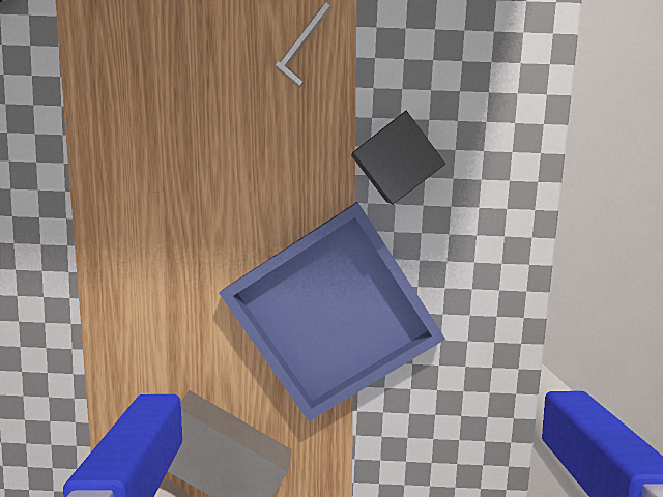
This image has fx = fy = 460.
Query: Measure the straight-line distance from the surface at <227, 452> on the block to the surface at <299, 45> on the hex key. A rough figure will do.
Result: 30 cm.
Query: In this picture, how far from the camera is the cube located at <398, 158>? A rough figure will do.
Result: 30 cm.
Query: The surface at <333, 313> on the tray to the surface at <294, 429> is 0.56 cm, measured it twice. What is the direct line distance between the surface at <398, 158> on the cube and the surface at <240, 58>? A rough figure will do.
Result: 14 cm.
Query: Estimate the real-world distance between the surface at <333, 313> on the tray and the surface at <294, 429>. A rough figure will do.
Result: About 10 cm, going by the photo. Is 0.56 cm a typo?
